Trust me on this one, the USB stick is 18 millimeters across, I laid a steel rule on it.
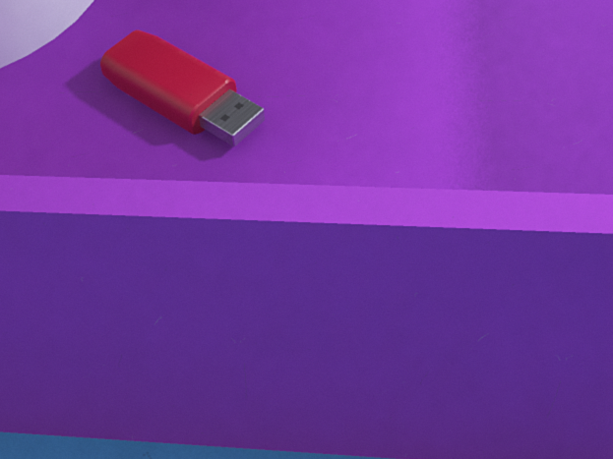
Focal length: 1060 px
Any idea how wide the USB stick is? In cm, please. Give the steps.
Actual span = 1.8 cm (from the question)
Answer: 1.8 cm
